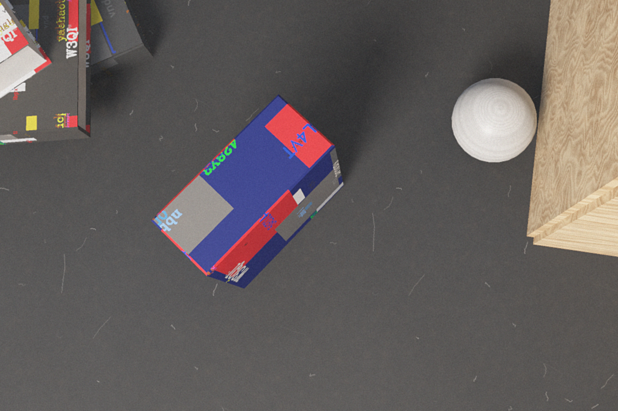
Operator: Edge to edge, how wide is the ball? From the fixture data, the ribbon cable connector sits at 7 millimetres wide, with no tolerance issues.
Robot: Approximately 38 millimetres.
